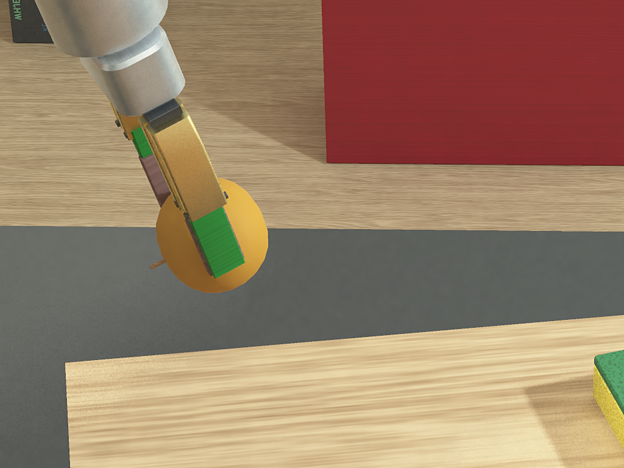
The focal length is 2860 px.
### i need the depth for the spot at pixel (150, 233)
2 m.

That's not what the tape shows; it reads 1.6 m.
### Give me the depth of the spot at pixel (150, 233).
1.6 m.

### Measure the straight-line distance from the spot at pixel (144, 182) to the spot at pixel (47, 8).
1.5 m.

